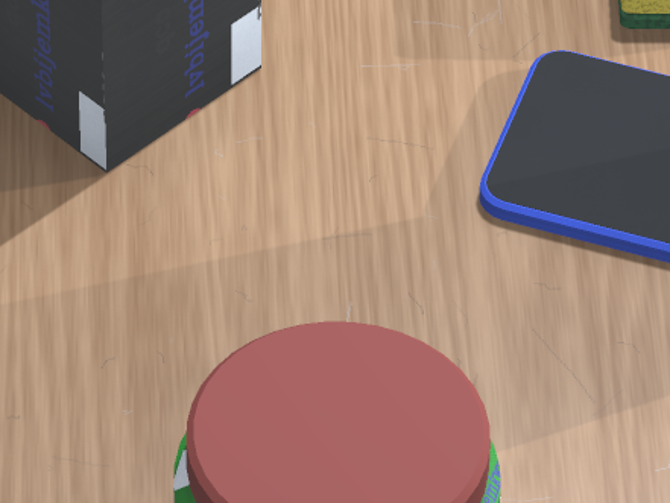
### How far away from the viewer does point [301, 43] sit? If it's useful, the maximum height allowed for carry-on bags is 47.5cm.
It's roughly 140.8cm from the lens.

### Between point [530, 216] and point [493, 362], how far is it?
5.8cm

